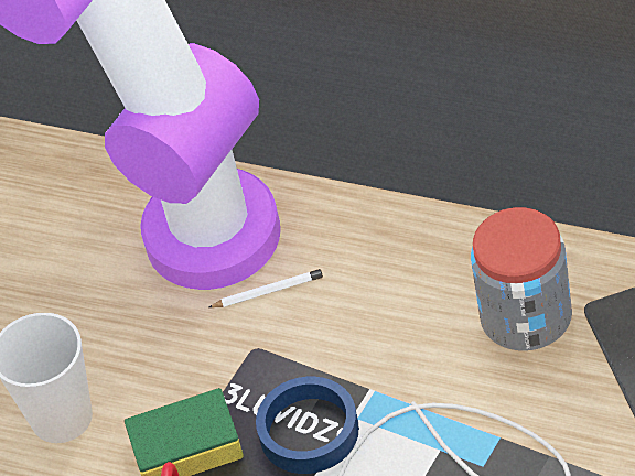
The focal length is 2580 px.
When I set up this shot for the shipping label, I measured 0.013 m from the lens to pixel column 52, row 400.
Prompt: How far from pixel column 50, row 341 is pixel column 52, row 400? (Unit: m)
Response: About 0.07 m, straight-line.

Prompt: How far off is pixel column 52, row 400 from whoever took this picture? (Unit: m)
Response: Roughly 2.37 m. The 0.013 m figure must have the wrong number or unit.

